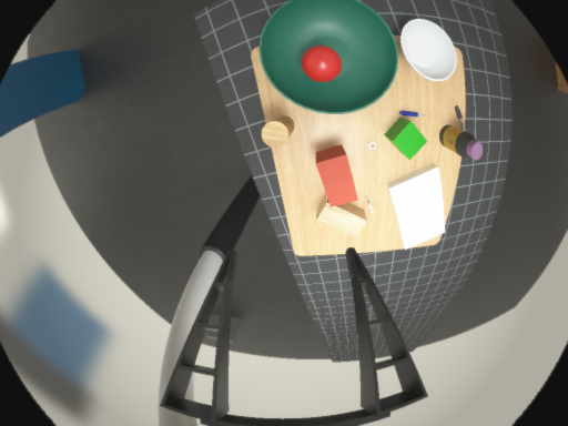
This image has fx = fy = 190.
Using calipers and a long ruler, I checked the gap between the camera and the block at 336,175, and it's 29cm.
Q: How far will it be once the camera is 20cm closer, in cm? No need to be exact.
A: 9cm.
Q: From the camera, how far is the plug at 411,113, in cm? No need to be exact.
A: 25cm.
